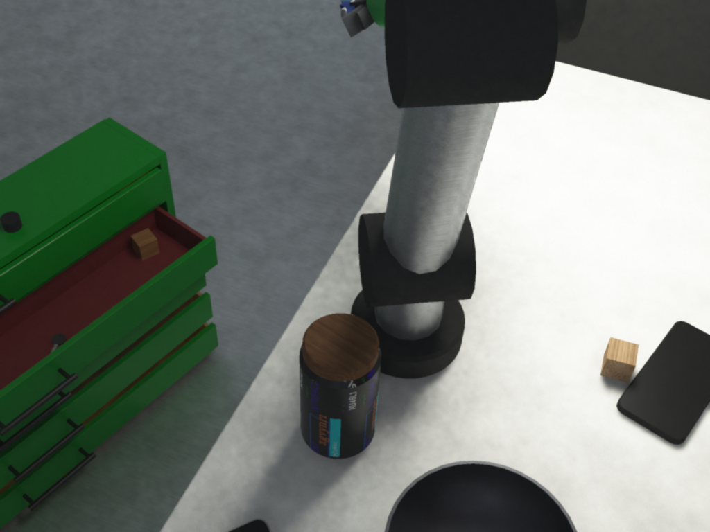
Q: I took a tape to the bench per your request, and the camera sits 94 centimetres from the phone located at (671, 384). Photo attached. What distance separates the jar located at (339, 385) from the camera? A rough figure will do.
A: Around 79 centimetres.
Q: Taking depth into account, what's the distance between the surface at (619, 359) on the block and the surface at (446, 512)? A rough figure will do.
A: Around 25 centimetres.
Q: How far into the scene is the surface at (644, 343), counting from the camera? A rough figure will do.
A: Around 99 centimetres.
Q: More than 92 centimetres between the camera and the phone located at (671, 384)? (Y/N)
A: Y.
